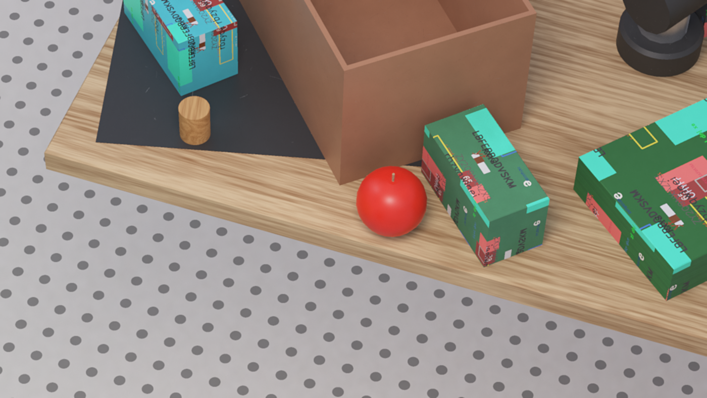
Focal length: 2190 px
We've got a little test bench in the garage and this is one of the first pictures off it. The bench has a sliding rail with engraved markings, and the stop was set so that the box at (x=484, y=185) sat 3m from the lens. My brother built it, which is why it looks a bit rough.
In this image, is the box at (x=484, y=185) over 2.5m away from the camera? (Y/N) Y
